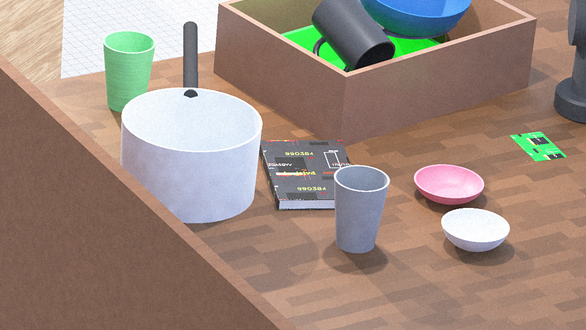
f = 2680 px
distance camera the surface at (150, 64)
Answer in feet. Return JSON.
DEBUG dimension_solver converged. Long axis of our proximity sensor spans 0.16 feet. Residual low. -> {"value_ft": 13.2}
